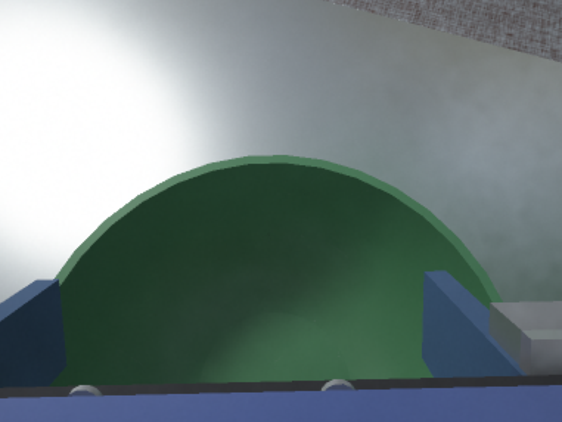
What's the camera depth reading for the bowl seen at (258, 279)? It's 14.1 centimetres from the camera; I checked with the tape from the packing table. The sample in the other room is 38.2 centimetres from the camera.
14.1 centimetres

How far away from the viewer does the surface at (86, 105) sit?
16.9 centimetres

